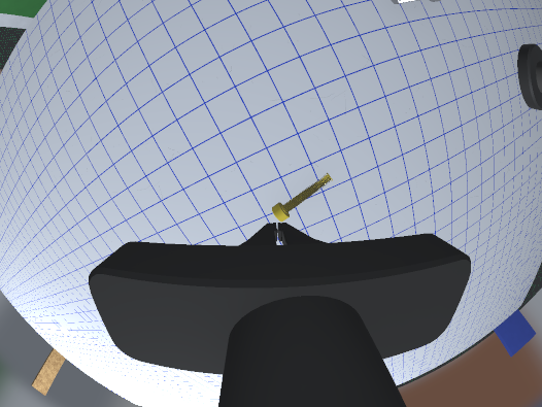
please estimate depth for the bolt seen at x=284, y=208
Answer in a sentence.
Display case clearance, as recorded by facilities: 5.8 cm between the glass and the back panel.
Along the camera's viewing axis, the bolt seen at x=284, y=208 is 18.9 cm out.
